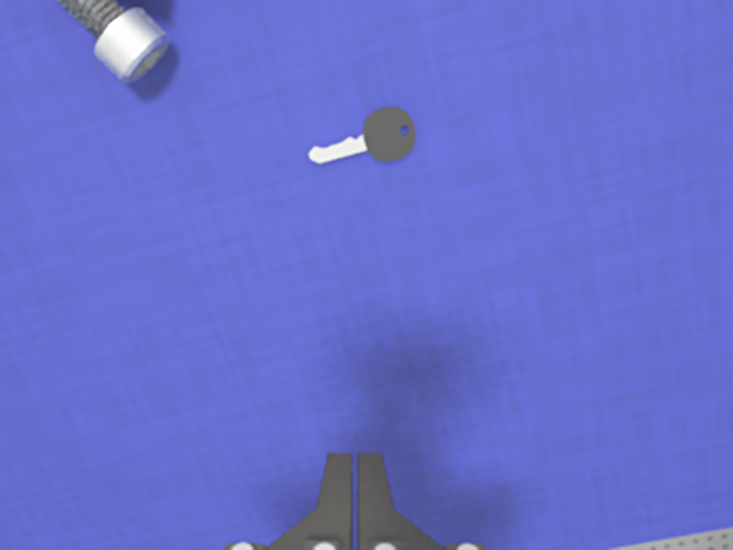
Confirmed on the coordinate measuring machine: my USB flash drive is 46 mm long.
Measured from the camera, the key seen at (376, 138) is 243 mm away.
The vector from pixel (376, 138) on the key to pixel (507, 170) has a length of 57 mm.
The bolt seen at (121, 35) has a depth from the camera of 209 mm.
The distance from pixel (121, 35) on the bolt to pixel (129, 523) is 254 mm.
